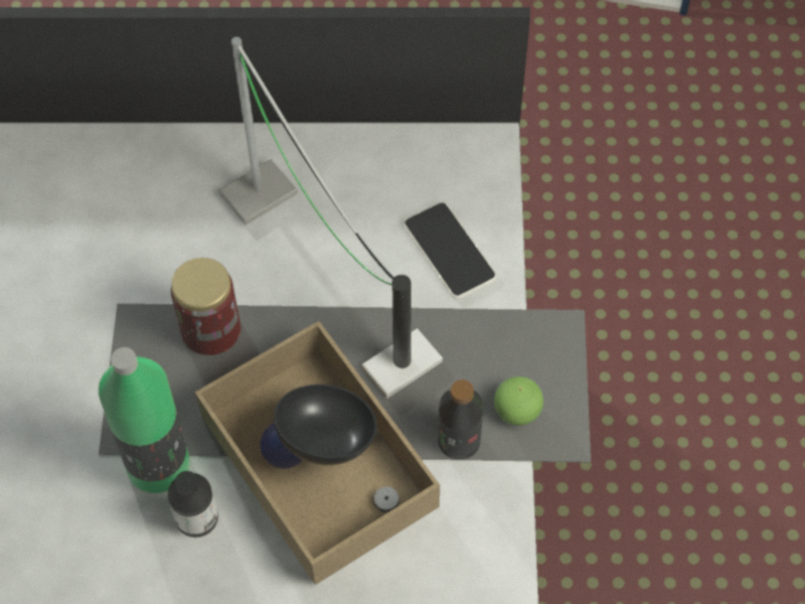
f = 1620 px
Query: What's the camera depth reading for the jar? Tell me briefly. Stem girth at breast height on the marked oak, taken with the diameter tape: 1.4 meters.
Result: It's 2.2 meters away.
